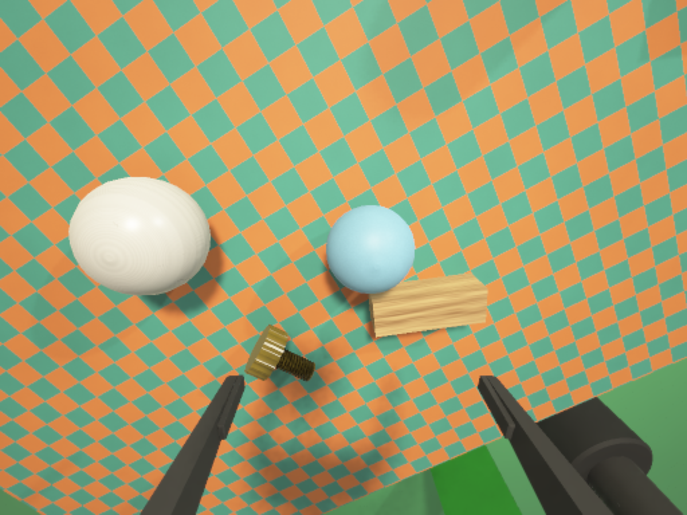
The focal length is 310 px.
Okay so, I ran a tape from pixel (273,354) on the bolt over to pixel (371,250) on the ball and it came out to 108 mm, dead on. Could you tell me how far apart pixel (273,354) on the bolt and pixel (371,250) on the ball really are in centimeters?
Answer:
10.8 cm
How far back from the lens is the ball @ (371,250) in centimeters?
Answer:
17 cm
